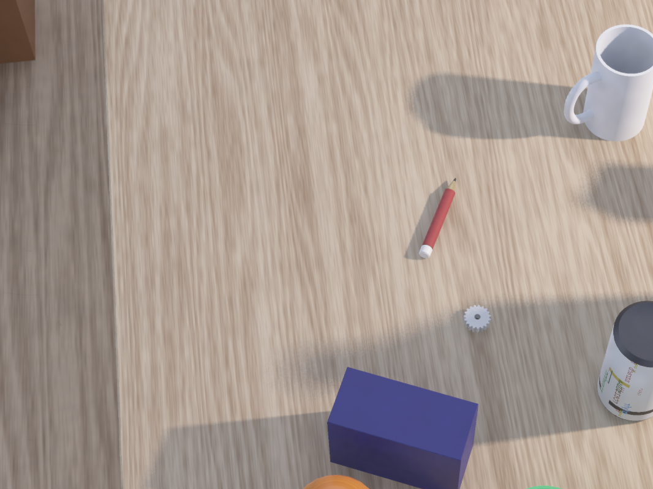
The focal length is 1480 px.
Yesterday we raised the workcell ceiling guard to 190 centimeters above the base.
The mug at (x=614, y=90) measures 7 centimeters across.
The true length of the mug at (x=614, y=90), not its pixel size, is 13 centimeters.
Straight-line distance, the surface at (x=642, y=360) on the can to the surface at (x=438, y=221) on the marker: 29 centimeters.
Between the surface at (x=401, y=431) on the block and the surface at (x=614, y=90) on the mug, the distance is 43 centimeters.
